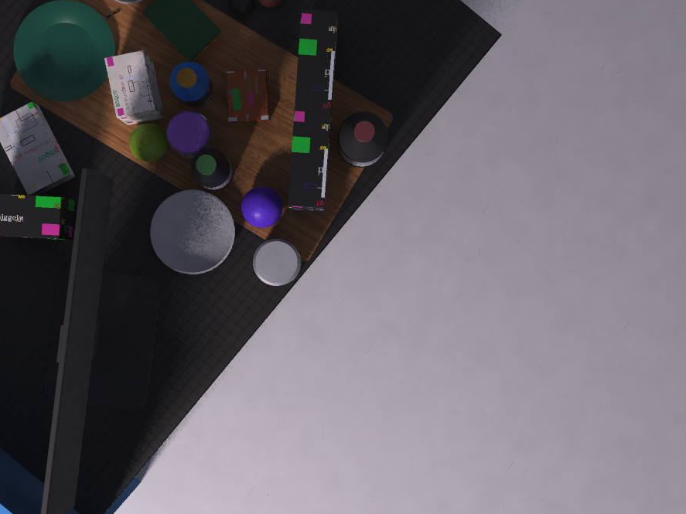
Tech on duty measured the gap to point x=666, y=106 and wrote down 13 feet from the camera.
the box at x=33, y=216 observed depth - 10 feet
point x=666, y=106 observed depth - 13 feet
